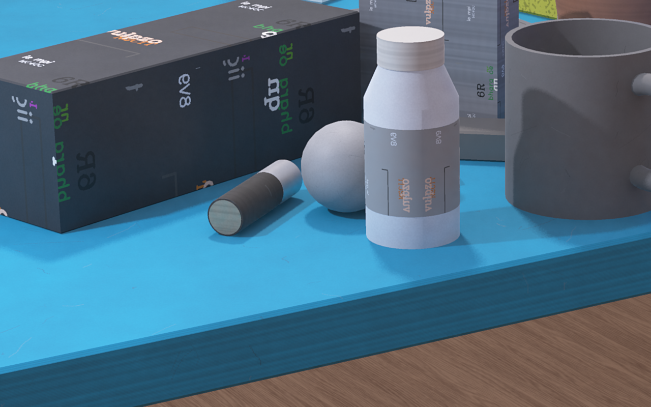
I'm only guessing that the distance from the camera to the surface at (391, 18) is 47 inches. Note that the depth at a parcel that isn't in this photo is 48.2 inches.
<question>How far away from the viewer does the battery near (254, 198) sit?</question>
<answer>42.6 inches</answer>
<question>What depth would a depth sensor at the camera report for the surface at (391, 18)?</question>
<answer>47.8 inches</answer>
